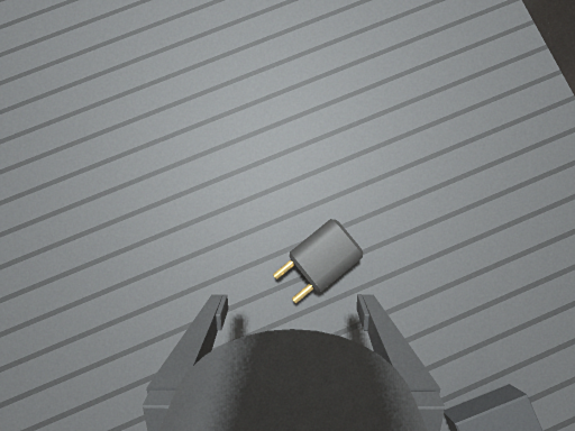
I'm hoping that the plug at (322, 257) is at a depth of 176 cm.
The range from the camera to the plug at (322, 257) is 19 cm.
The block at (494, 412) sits 18 cm from the camera.
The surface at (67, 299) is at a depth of 21 cm.
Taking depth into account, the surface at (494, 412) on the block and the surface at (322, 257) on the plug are 13 cm apart.
